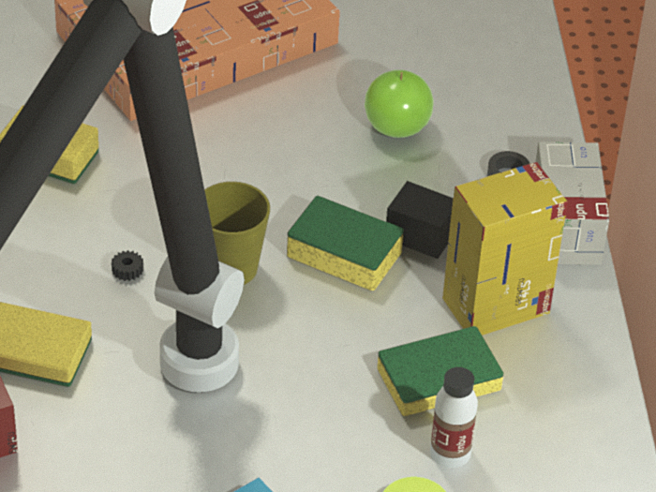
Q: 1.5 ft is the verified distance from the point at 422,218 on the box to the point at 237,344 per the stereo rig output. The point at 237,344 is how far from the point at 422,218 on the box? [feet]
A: 1.5
